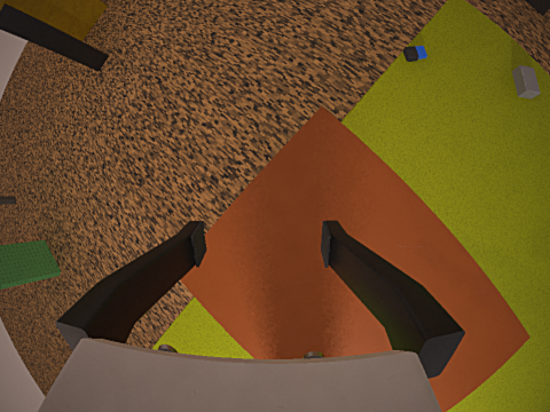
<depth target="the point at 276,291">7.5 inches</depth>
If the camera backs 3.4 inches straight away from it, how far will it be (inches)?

10.9

